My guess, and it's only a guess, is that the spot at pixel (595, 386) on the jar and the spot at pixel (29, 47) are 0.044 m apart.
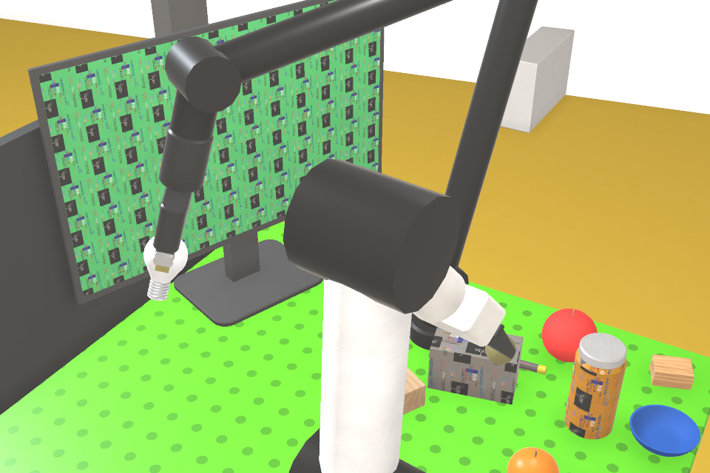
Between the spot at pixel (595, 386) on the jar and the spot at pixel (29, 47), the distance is 4.231 m.
